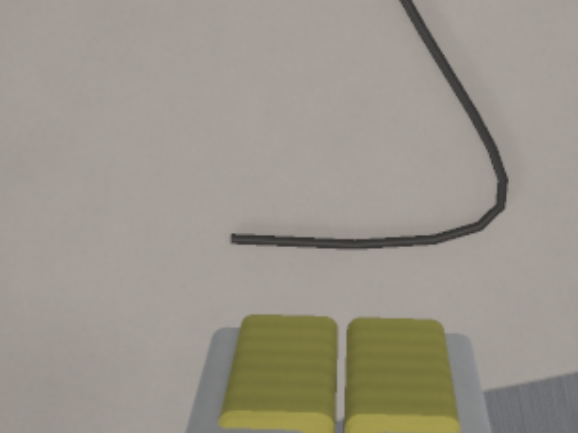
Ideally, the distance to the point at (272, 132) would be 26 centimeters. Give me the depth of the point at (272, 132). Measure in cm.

35.4

